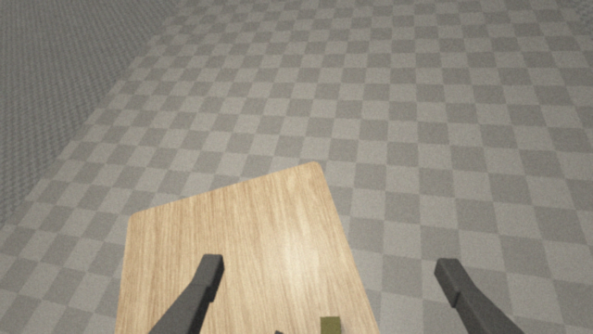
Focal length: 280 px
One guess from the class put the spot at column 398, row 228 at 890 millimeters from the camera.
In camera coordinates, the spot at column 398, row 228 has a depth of 438 millimeters.
